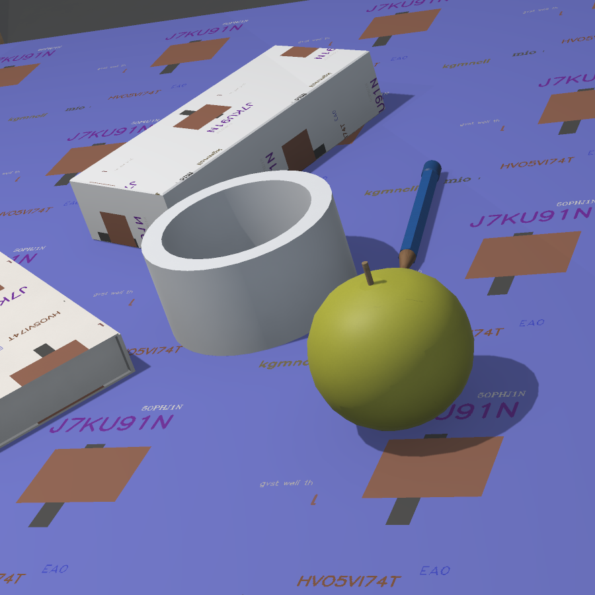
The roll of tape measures 0.094 m across.
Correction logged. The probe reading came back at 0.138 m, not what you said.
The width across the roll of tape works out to 0.138 m.
